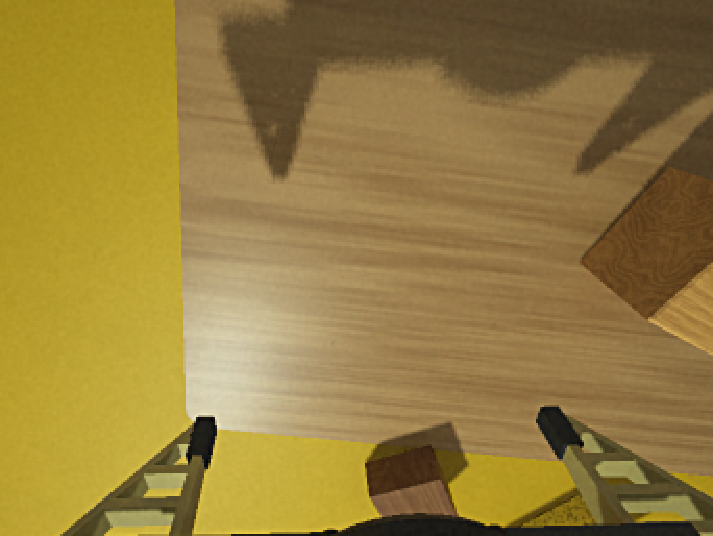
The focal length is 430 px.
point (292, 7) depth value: 14.2 cm
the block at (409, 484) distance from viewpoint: 22.4 cm
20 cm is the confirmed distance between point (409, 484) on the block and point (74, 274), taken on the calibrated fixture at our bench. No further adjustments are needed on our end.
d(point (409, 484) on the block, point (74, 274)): 20 cm
